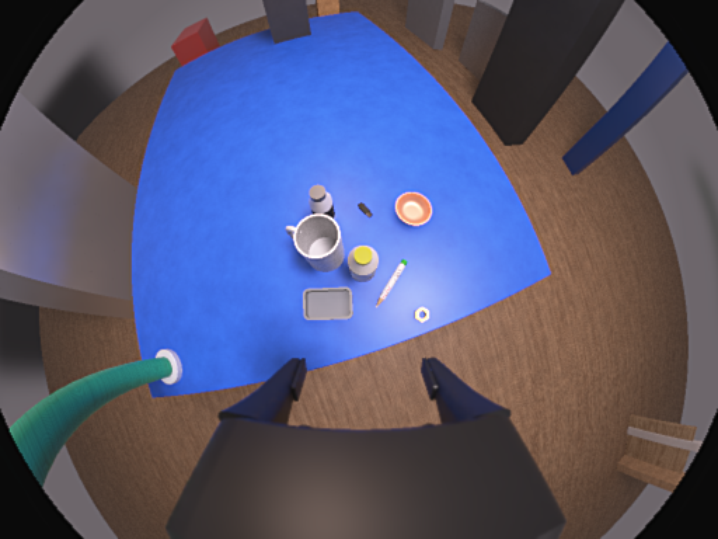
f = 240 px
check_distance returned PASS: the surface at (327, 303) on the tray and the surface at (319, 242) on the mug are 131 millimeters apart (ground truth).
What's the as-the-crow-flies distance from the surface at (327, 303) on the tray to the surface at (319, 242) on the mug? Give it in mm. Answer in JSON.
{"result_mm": 131}

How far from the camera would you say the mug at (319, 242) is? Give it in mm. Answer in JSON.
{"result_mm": 499}

